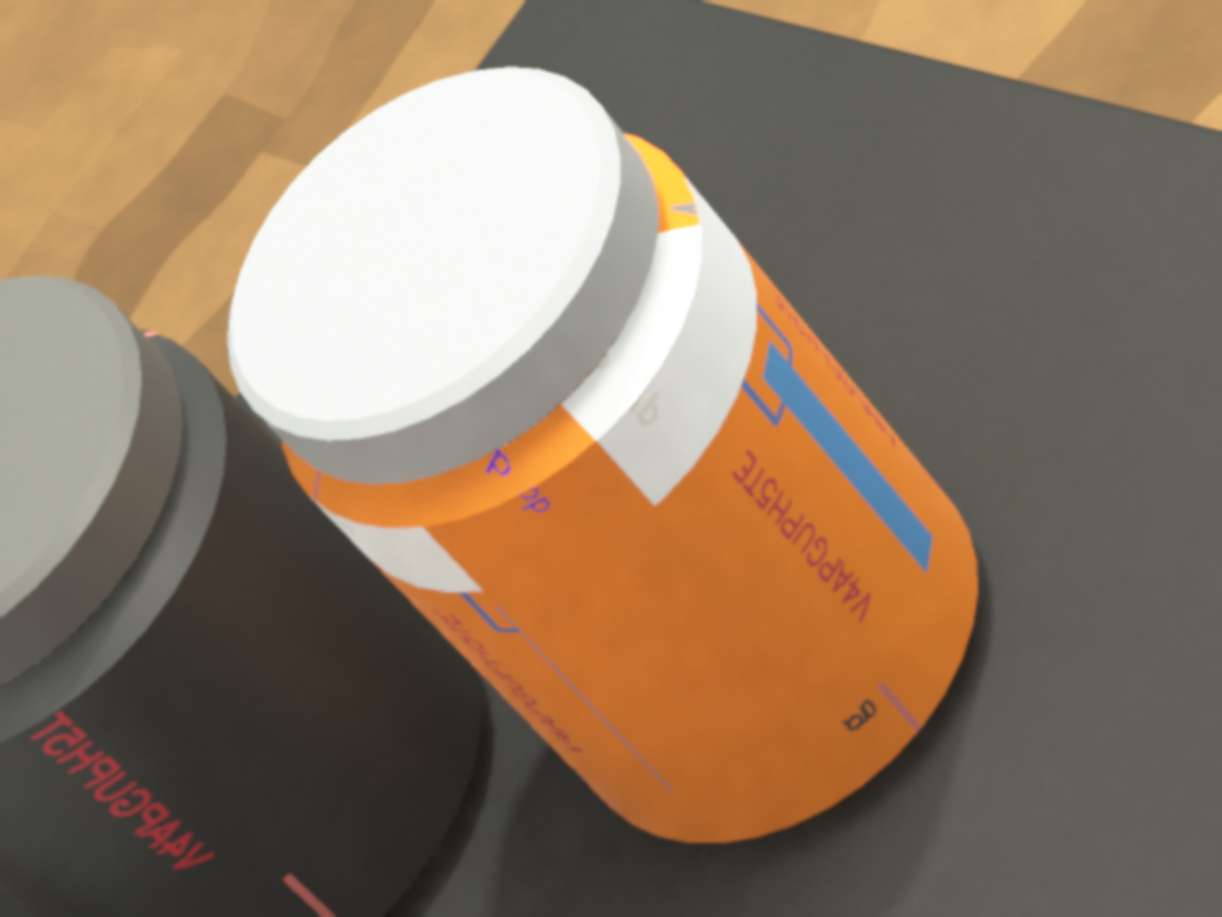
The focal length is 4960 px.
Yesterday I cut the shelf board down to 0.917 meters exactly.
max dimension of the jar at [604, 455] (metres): 0.125
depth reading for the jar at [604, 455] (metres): 0.696
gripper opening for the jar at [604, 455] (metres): 0.07
